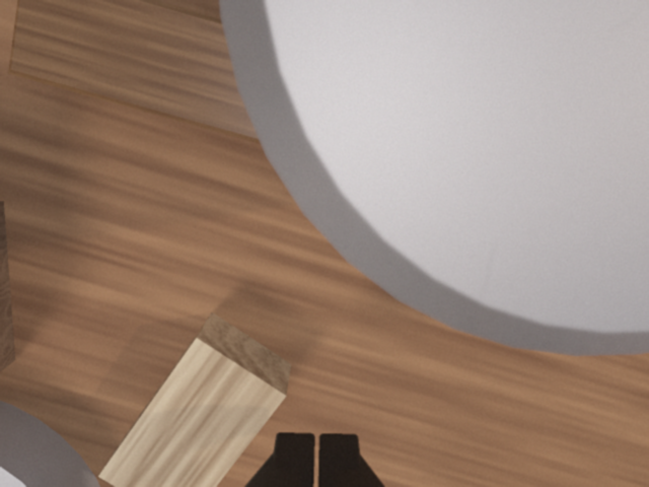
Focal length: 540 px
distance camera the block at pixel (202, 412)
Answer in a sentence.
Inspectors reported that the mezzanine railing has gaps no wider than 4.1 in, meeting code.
Along the camera's viewing axis, the block at pixel (202, 412) is 6.3 in out.
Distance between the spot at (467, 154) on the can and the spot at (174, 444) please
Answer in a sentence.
The segment joining the spot at (467, 154) on the can and the spot at (174, 444) has a length of 5.9 in.
